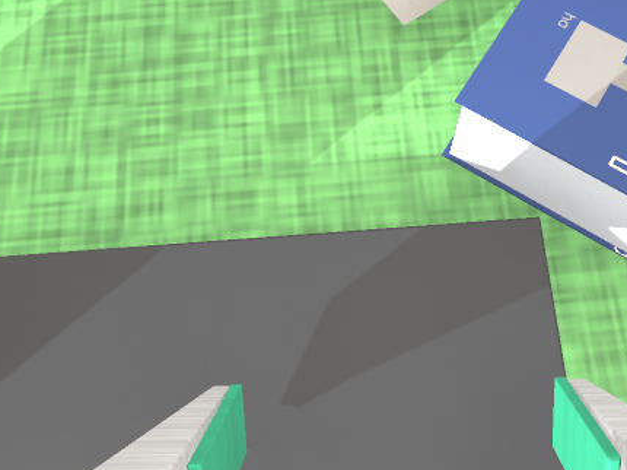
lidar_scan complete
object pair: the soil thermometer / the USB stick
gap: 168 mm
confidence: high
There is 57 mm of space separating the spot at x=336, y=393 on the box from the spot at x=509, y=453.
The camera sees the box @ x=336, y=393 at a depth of 193 mm.
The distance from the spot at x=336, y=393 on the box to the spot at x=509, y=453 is 57 mm.
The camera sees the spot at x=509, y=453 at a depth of 182 mm.
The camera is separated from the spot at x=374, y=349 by 196 mm.
